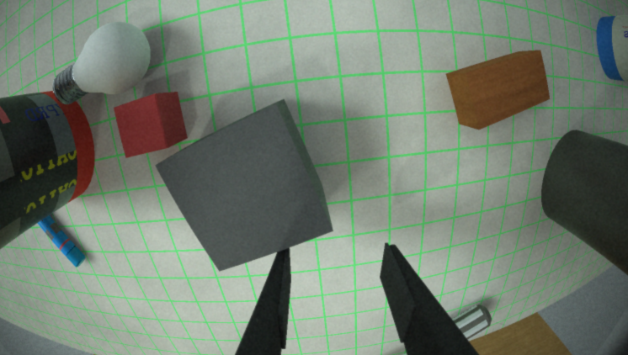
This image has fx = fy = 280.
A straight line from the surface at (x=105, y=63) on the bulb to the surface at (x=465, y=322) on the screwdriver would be 24 cm long.
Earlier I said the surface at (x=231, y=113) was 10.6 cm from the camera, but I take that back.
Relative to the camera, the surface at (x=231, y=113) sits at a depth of 11.5 cm.
